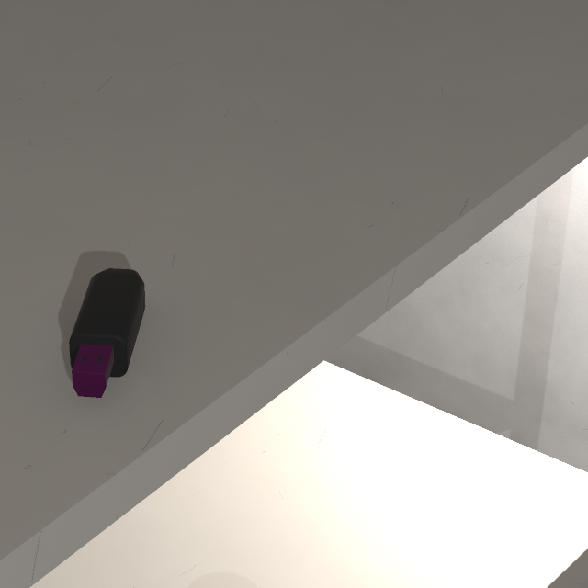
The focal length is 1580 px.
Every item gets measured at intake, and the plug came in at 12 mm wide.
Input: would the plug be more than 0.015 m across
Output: no
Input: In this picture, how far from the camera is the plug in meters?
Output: The range from the camera to the plug is 0.297 m.
